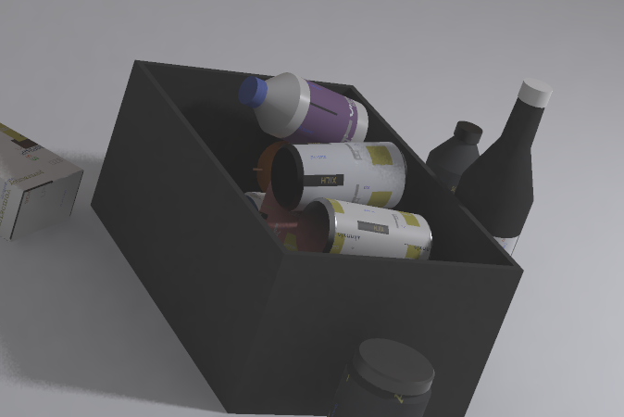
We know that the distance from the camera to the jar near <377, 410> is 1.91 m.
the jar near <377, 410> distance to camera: 1.91 m
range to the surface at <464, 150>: 2.4 m
